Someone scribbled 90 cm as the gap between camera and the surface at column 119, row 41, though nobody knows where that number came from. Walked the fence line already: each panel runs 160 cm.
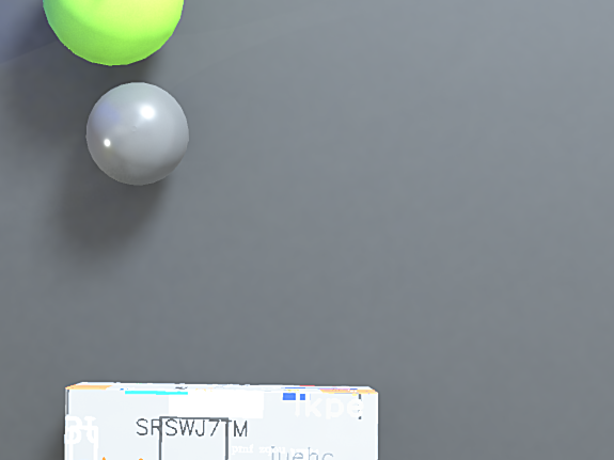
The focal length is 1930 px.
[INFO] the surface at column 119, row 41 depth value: 105.8 cm.
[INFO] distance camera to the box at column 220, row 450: 101.3 cm.
